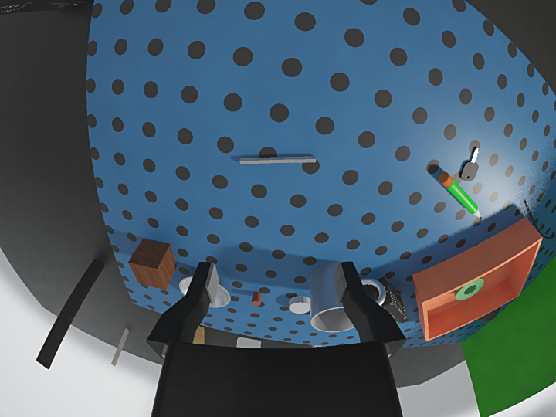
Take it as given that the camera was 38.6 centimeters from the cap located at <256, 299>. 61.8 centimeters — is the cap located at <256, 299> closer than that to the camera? yep
